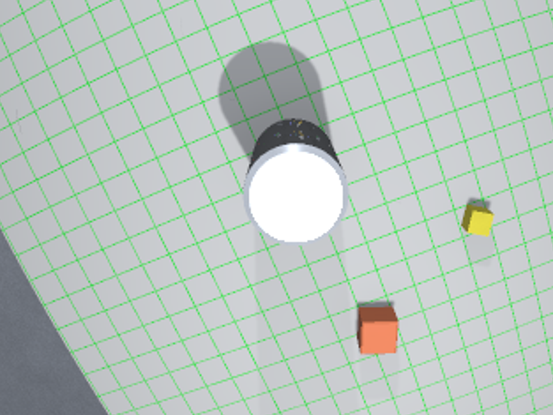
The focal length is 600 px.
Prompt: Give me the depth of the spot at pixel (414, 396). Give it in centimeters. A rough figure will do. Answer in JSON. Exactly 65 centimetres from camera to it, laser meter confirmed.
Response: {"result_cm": 65}

